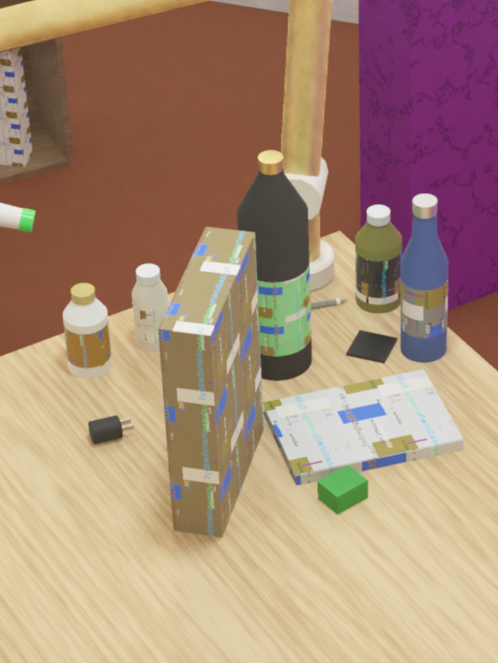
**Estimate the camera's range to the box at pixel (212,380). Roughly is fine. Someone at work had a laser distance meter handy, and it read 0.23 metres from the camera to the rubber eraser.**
2.6 metres.

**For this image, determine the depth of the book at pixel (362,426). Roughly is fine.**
2.8 metres.

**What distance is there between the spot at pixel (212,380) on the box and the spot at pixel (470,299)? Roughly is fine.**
2 metres.

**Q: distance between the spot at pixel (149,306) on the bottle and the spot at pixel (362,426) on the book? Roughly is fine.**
0.3 metres.

